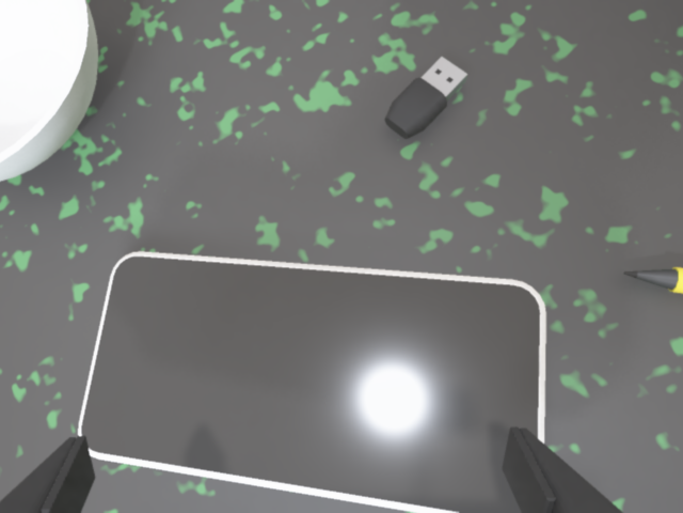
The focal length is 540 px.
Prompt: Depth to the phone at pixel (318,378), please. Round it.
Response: Roughly 17 cm

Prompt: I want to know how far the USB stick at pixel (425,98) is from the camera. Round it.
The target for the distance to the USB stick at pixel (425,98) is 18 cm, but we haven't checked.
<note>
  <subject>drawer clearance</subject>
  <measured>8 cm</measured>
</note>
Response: Roughly 19 cm

